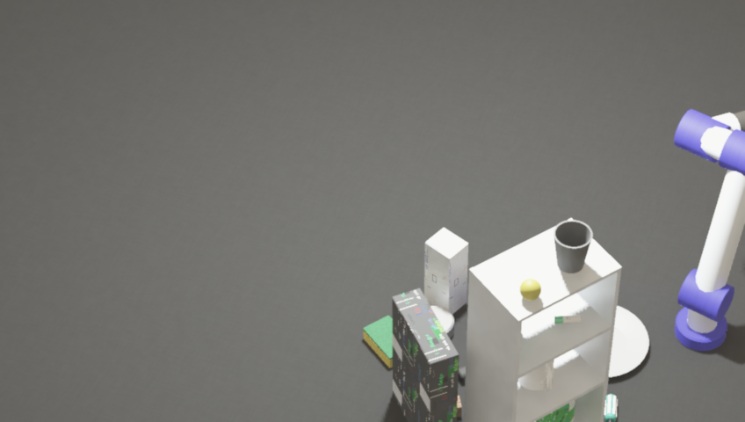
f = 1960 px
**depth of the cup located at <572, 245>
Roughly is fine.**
The camera is 361 centimeters from the cup located at <572, 245>.

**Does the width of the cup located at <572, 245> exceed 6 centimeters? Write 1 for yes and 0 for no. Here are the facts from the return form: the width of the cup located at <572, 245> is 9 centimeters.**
1

